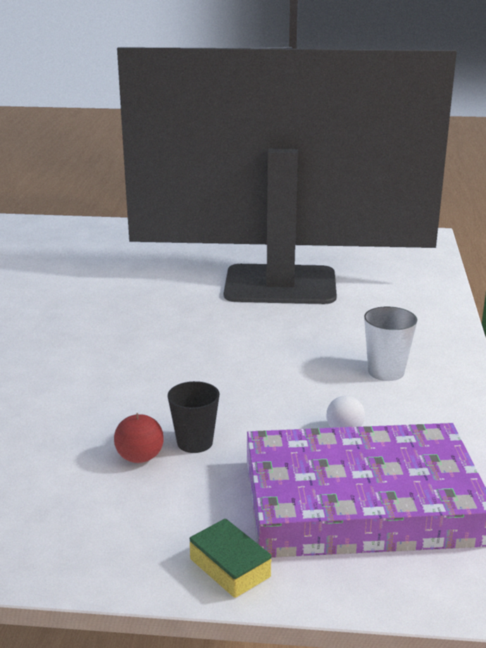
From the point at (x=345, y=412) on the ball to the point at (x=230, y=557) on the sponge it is 33.3 cm.
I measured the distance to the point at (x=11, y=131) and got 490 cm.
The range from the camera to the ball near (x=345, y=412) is 122.4 cm.
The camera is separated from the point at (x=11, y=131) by 490 cm.
